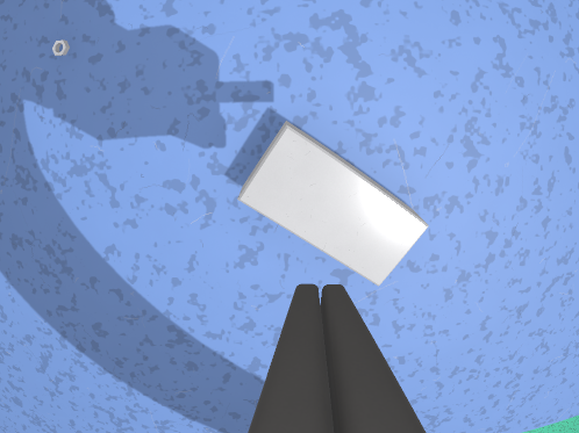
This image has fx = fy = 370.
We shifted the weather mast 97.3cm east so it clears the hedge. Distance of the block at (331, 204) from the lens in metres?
approximately 0.203 meters
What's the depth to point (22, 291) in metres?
approximately 0.252 meters
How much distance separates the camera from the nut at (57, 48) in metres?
approximately 0.19 meters
